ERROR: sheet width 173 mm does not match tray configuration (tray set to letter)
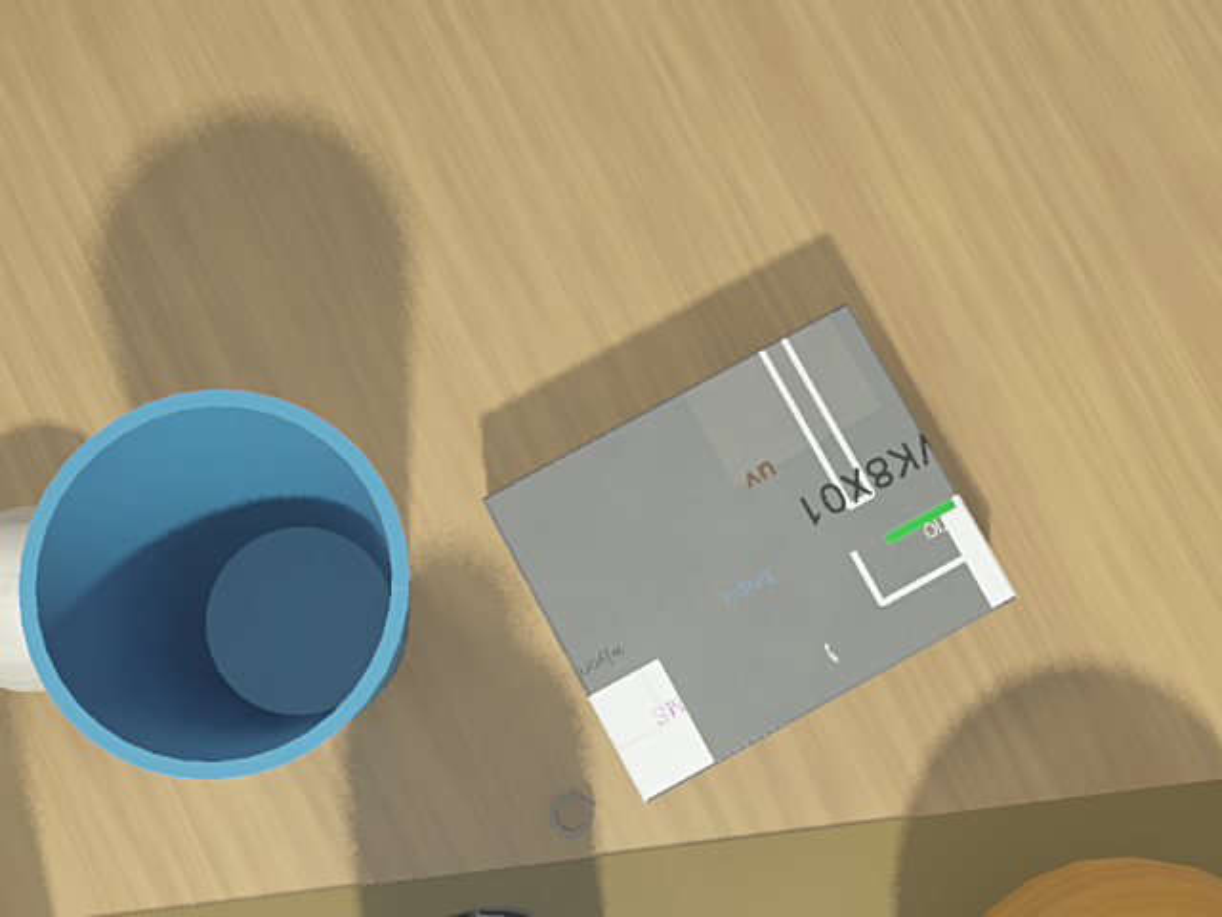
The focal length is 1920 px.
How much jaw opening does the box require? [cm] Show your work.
Distance from the camera ~ 40.7 cm
Opposite edges: (563, 651), (931, 448)
Size in pixels = sqrt((931 - 563)**2 + (651 - 448)**2) = 420 px
Actual size = distance from the camera * size in pixels / focal length = 40.7 * 420 / 1920 = 8.9 cm
